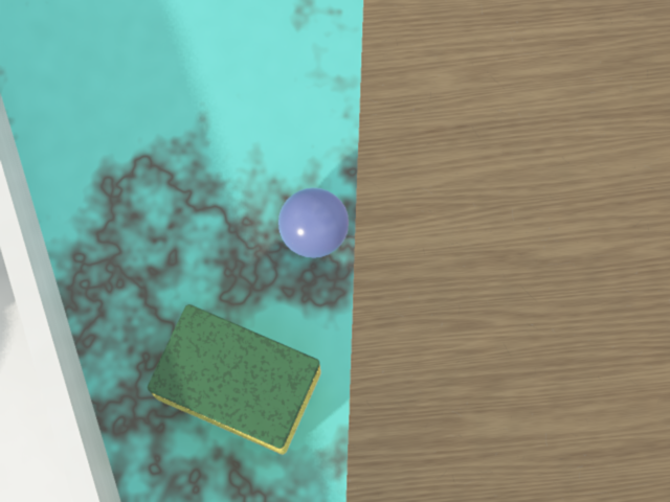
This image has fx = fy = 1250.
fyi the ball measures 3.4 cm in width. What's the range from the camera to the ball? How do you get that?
Real size ≈ 3.4 cm, as given
Edge pixels: (289, 198), (338, 247)
Size in pixels = √((338 − 289)² + (247 − 198)²) = 69 px
Depth = focal length × real size ÷ size in pixels = 1250 × 3.4 ÷ 69 = 61.6 cm
